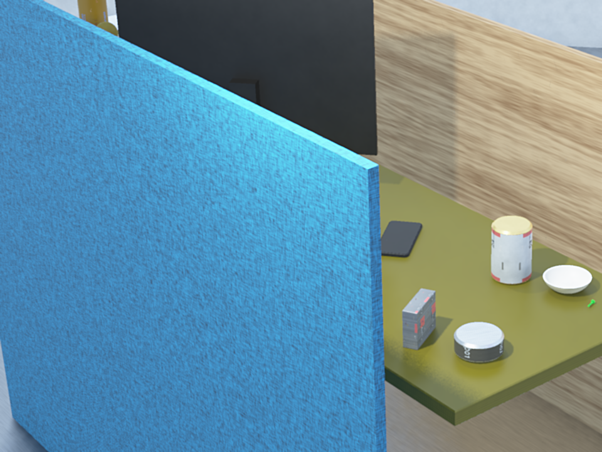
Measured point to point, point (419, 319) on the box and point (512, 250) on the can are 0.28 m apart.
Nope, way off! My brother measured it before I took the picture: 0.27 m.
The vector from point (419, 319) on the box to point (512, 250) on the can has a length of 0.27 m.
